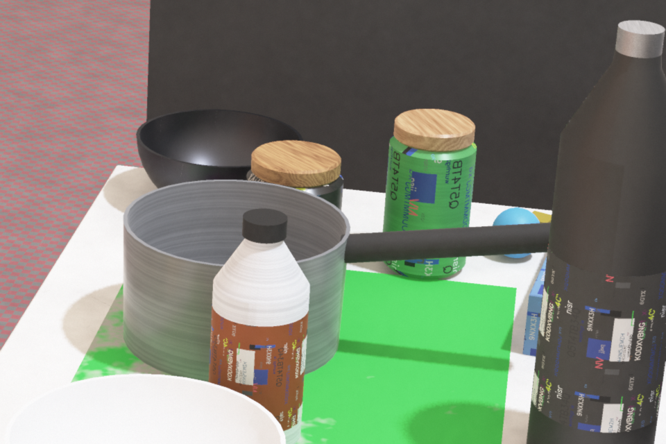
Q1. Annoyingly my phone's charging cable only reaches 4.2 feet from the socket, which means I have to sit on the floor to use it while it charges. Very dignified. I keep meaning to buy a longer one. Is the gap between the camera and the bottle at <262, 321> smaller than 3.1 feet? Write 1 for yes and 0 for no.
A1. 0

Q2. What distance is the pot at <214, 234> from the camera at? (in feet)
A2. 5.5 feet.

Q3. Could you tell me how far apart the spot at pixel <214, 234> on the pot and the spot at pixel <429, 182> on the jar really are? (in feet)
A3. 0.6 feet.

